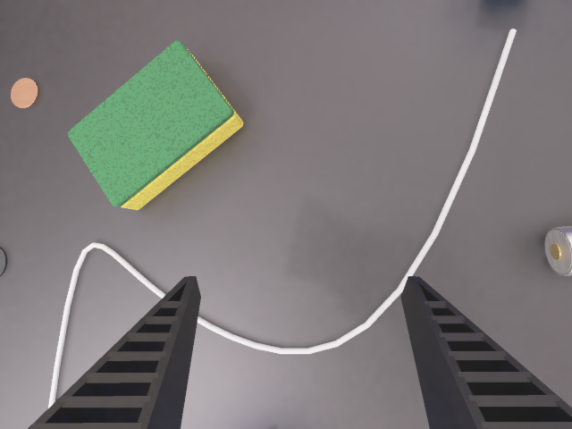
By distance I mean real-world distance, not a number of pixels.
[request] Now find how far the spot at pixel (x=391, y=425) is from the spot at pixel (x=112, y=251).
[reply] 21.2 cm
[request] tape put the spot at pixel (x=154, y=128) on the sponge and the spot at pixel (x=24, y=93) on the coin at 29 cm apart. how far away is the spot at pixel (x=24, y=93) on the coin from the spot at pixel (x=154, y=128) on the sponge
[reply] 29 cm
